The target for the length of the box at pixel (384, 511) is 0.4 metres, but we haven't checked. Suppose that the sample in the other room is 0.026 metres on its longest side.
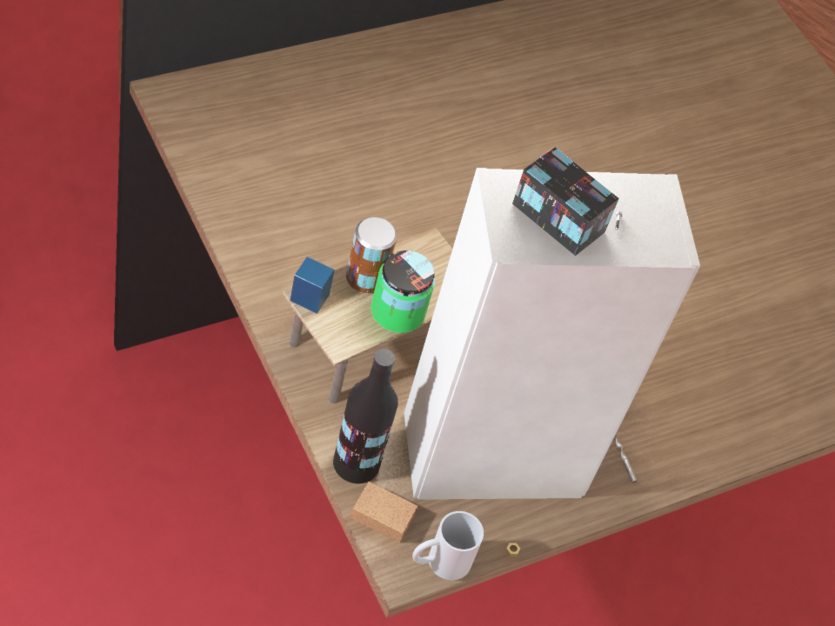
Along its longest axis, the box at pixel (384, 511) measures 0.1 metres.
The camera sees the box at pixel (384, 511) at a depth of 2.5 metres.
